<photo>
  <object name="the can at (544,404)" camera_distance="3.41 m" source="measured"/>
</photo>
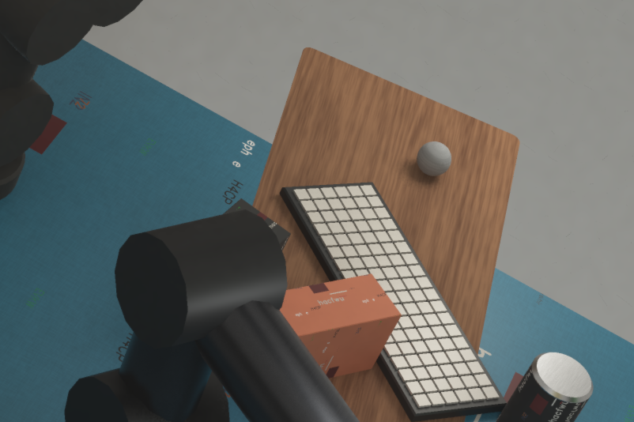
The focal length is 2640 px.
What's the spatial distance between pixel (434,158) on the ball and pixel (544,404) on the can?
approximately 0.53 m
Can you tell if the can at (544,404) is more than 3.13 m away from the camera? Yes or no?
yes
